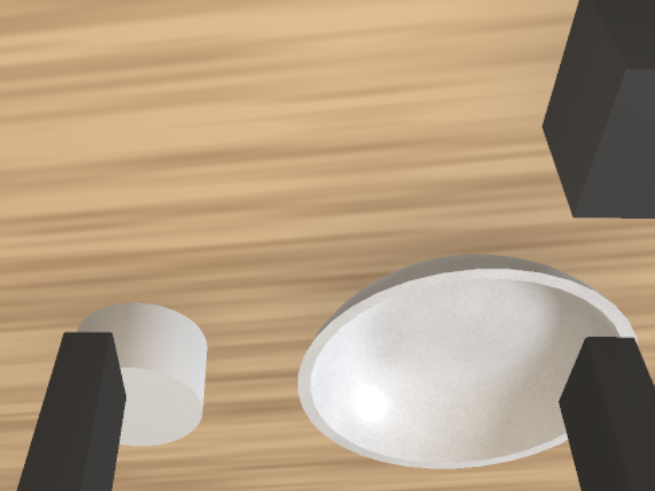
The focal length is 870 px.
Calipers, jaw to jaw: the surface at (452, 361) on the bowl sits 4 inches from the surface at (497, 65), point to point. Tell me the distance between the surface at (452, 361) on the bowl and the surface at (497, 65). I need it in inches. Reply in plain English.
Straight line: 4 inches.
